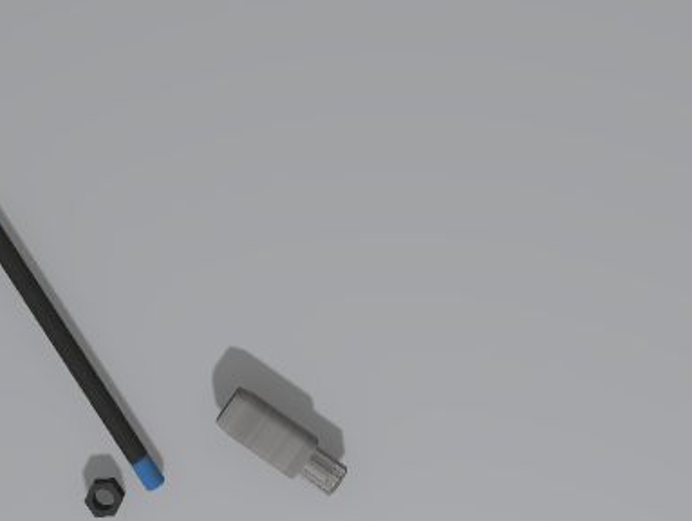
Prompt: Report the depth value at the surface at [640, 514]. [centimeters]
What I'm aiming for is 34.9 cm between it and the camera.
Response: The surface at [640, 514] sits 41.6cm from the camera.

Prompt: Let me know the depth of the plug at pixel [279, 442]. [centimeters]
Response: The distance from the camera to the plug at pixel [279, 442] is 39.6cm.

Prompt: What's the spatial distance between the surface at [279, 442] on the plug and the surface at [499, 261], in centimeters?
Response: Going straight from the surface at [279, 442] on the plug to the surface at [499, 261] covers 10.5cm.

